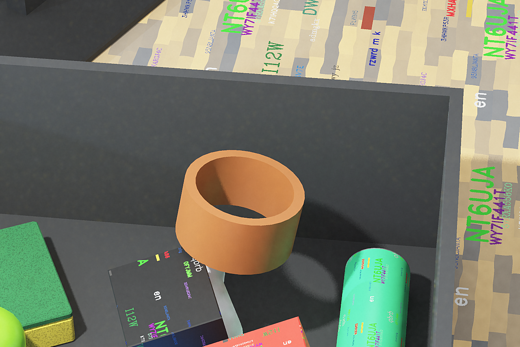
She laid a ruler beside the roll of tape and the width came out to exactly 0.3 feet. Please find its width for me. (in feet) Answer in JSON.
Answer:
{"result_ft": 0.3}
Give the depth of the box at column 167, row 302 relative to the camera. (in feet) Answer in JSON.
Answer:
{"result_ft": 4.3}
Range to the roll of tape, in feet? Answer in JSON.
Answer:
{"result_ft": 4.3}
